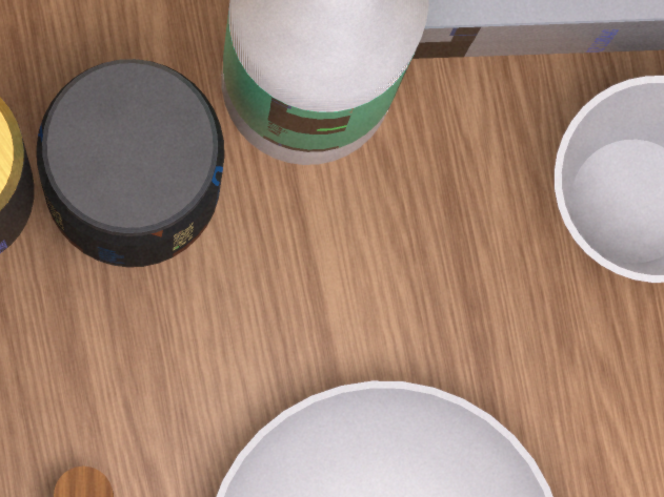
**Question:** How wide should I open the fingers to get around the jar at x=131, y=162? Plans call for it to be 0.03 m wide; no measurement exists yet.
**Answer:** It measures about 0.08 m.

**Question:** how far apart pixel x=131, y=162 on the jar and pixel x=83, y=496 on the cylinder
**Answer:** Straight line: 0.16 m.

